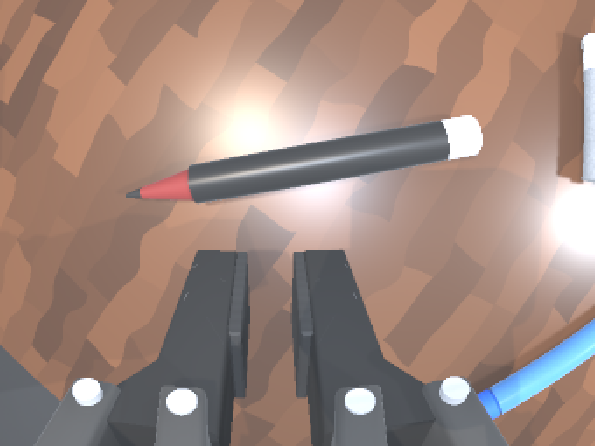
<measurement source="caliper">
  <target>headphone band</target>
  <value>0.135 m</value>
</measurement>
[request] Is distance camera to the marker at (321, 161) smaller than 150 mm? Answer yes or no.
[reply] yes
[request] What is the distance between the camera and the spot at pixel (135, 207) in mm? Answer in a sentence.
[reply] The z-distance from the camera to the spot at pixel (135, 207) is 128 mm.
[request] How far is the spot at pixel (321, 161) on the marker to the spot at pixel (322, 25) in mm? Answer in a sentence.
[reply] In the real scene, the spot at pixel (321, 161) on the marker and the spot at pixel (322, 25) are separated by 46 mm, point to point.
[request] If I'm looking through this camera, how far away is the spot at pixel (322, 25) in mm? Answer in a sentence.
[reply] The spot at pixel (322, 25) sits 118 mm from the camera.
